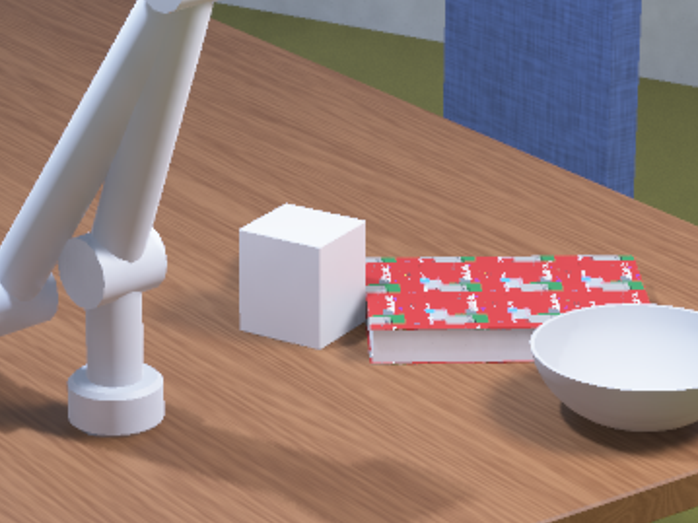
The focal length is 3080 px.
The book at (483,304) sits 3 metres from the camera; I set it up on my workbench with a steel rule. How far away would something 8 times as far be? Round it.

24 metres

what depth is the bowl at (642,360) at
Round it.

2.9 metres

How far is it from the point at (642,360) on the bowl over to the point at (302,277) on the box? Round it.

0.3 metres

